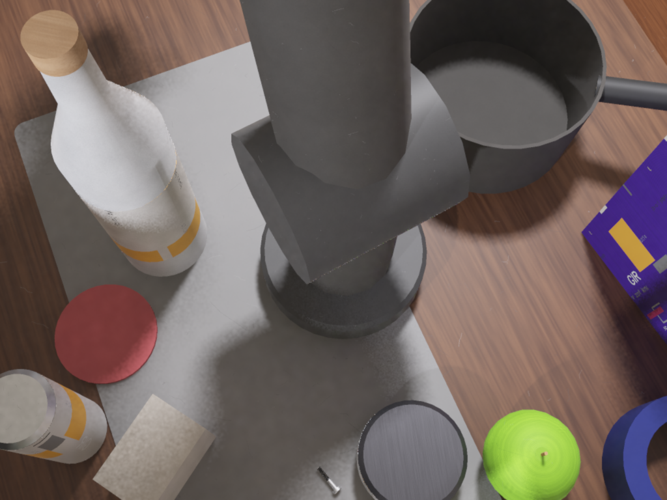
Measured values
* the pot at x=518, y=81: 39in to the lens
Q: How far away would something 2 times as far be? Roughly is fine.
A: 78in
